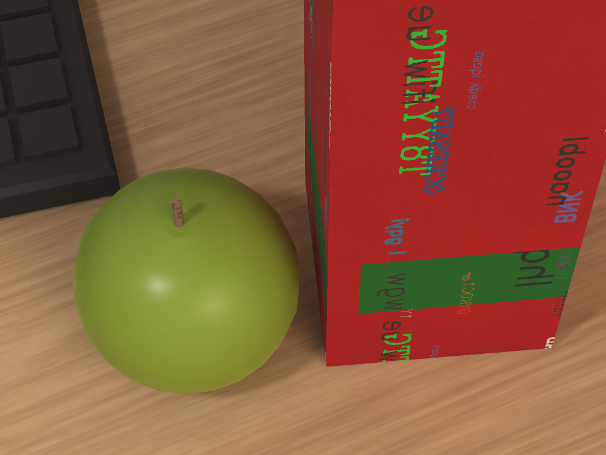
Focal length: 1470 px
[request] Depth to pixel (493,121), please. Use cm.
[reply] 32.5
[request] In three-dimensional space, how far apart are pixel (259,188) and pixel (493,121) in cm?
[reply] 13.7
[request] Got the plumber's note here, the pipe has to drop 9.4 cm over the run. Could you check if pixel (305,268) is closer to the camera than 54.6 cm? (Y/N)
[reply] Y
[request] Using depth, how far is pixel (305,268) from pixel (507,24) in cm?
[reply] 15.2
